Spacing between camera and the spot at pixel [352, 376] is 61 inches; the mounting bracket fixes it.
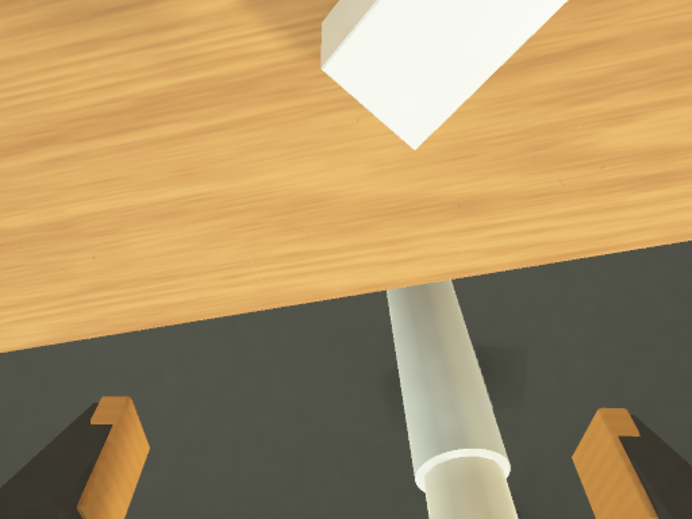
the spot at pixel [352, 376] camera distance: 61 inches
